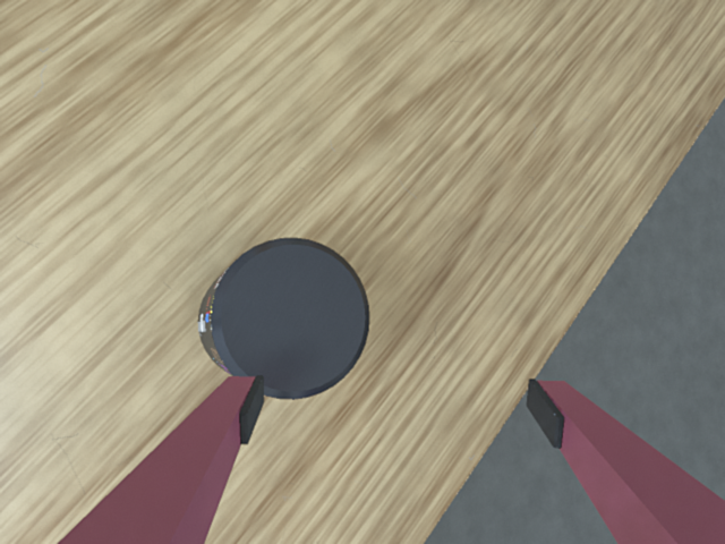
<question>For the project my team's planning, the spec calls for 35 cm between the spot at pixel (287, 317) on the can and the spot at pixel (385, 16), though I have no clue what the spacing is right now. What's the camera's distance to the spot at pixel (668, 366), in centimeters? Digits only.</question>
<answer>161.5</answer>
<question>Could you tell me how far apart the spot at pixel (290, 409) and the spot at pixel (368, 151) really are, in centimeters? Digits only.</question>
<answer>18.8</answer>
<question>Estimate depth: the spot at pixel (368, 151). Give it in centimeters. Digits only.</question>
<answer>37.9</answer>
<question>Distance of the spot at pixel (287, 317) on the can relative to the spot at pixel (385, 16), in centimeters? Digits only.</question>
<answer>27.1</answer>
